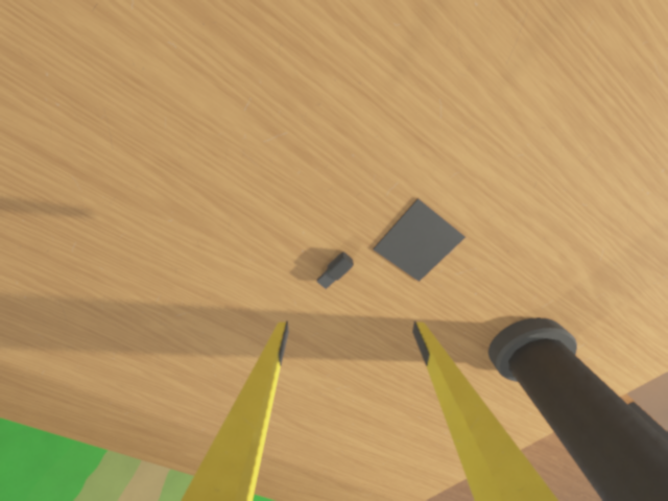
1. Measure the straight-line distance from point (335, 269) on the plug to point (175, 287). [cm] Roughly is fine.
Approx. 18 centimetres
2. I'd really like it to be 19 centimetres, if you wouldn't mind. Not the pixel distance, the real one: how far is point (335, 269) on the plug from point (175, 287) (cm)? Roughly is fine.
Approx. 18 centimetres
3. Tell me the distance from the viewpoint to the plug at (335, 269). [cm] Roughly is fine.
Approx. 24 centimetres
